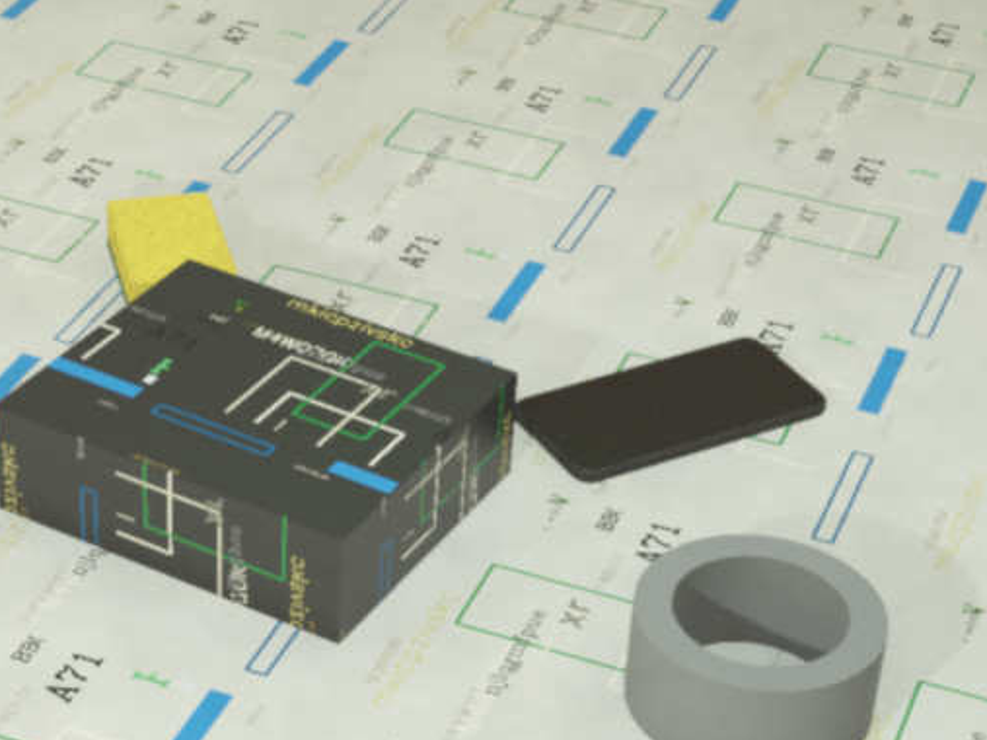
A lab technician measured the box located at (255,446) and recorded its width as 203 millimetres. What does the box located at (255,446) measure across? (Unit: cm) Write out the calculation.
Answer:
Actual size ≈ 20.3 cm (from the question)
No estimate is needed, so the answer is 20.3 cm.
